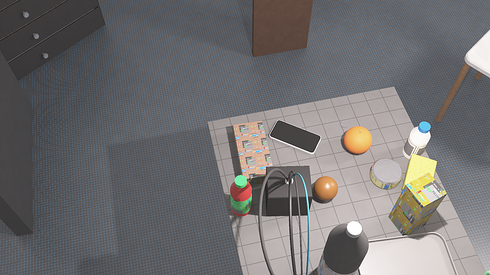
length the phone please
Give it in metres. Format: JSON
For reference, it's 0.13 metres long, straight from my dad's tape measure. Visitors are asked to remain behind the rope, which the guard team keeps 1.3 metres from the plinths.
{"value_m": 0.13}

